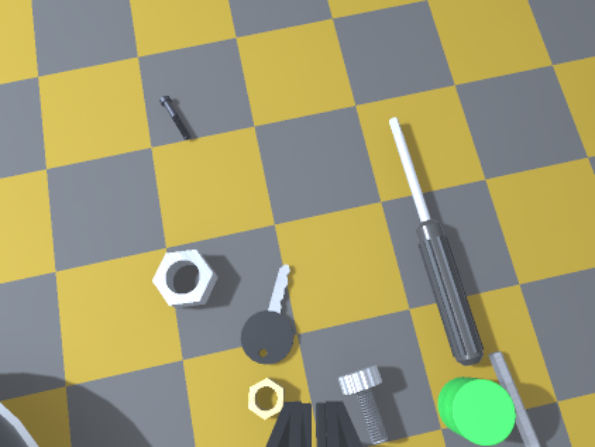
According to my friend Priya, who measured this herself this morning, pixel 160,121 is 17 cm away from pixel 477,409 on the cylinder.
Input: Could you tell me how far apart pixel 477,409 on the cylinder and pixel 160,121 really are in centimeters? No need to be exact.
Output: Straight line: 17 cm.
